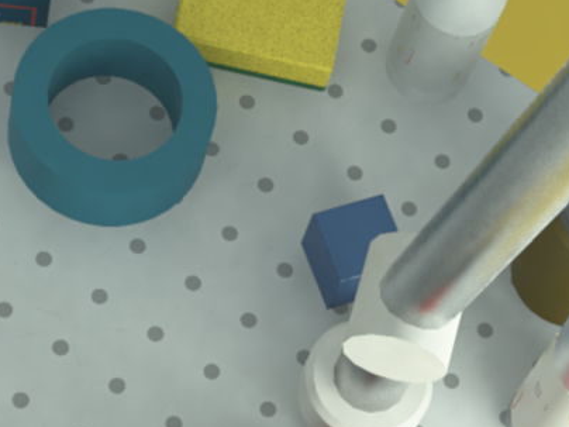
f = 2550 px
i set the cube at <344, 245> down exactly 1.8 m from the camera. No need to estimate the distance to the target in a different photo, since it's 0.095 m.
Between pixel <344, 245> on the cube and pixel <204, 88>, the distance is 0.152 m.
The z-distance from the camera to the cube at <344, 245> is 1.8 m.
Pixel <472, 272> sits 1.52 m from the camera.
